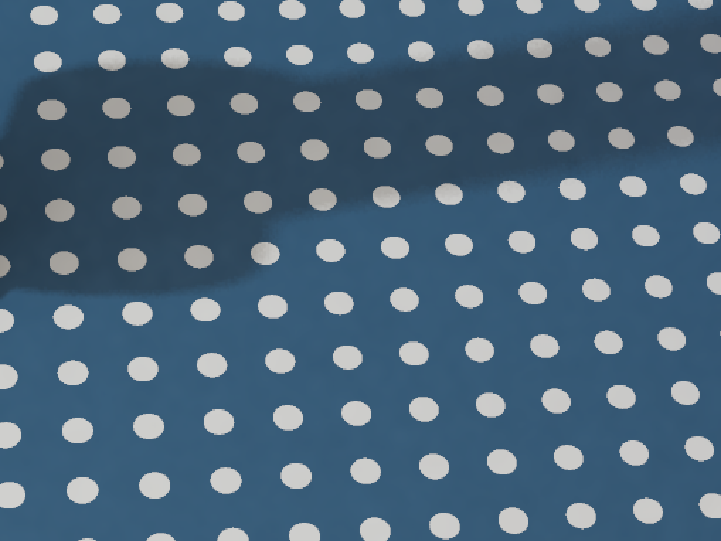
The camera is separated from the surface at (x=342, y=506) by 0.87 m.
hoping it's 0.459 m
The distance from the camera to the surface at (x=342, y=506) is 0.87 m.
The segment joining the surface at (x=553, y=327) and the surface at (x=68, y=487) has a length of 0.198 m.
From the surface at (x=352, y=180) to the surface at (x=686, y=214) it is 0.137 m.
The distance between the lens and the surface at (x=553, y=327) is 0.928 m.
